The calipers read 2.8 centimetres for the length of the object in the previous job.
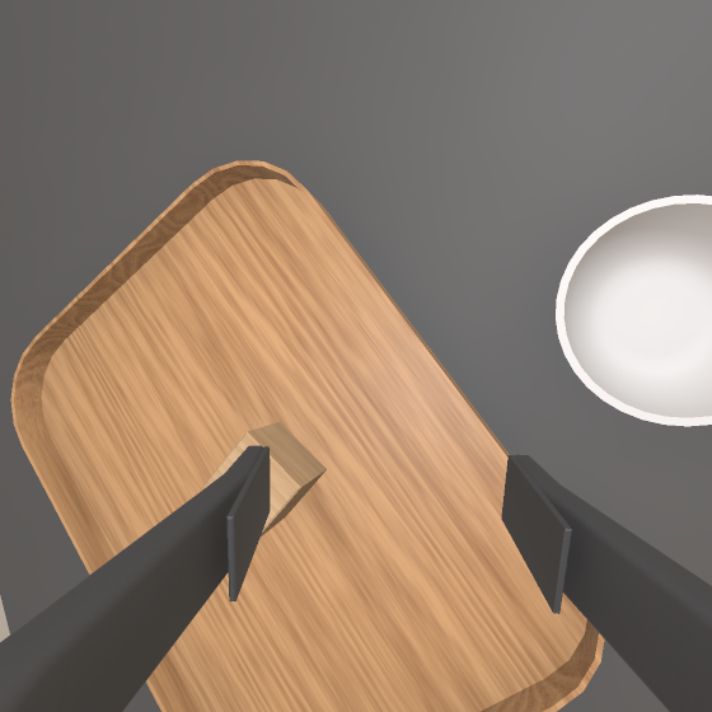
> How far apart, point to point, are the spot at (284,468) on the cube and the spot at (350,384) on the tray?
approx 5.1 centimetres
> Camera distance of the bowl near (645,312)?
The camera is 17.9 centimetres from the bowl near (645,312).
